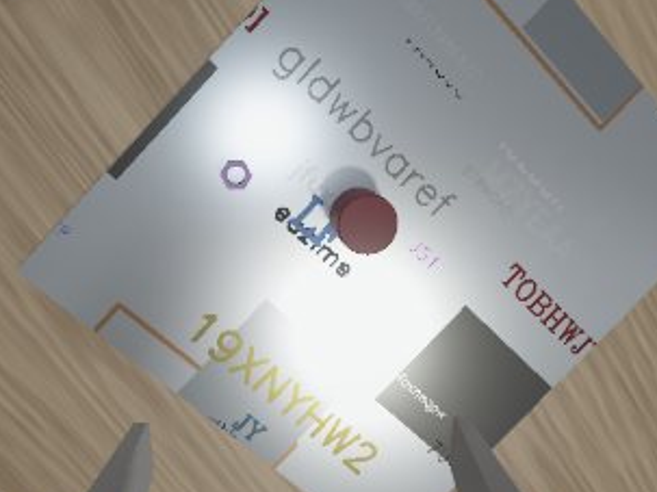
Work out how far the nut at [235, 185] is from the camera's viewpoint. 36.9 centimetres.
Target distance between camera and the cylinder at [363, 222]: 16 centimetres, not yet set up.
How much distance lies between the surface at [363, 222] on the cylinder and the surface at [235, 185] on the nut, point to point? 7.6 centimetres.
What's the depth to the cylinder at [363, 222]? 36.5 centimetres.
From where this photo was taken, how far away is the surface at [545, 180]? 40.8 centimetres.
